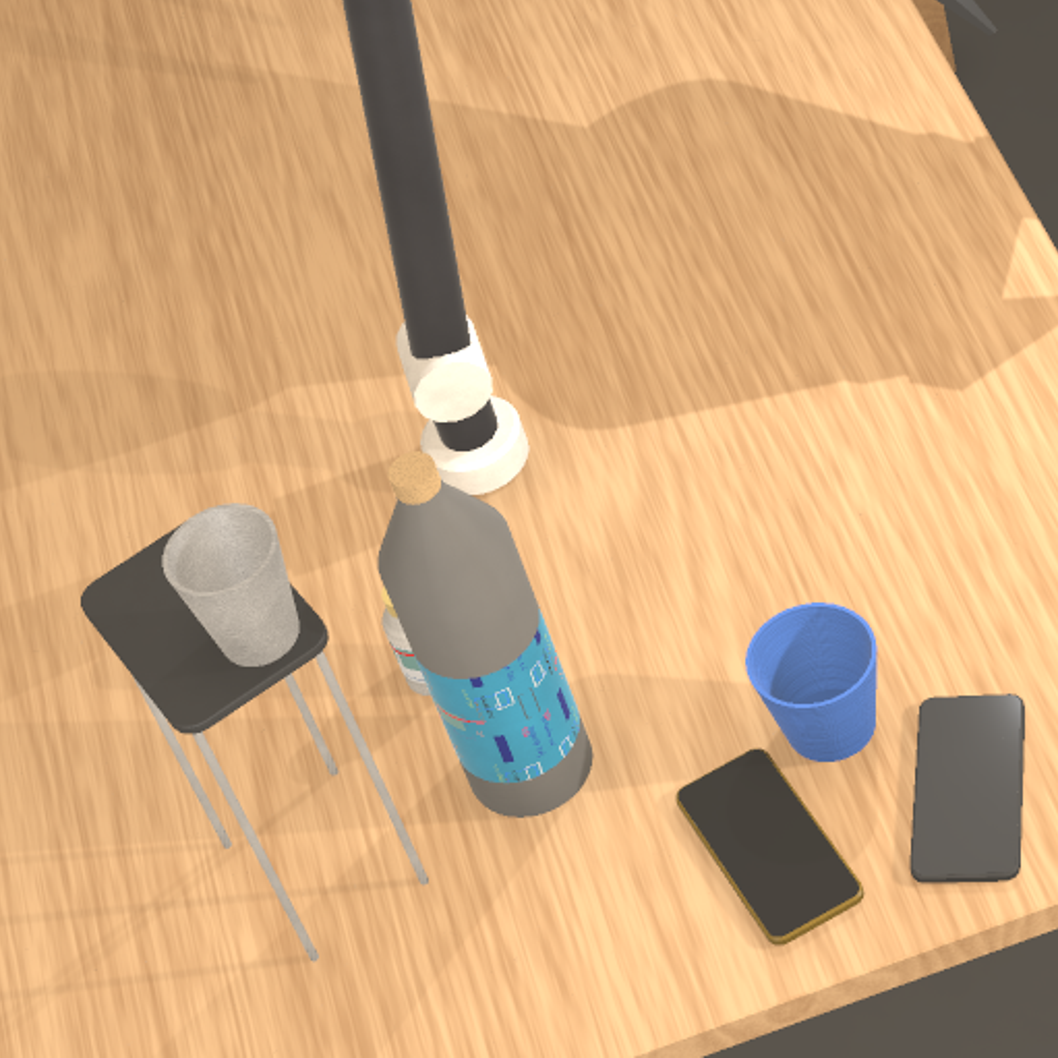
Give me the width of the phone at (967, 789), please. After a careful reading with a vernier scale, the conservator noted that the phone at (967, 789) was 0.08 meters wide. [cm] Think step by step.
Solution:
Actual size ~ 8.0 cm (from the question)
There's nothing to calculate: the width is 8.0 cm.
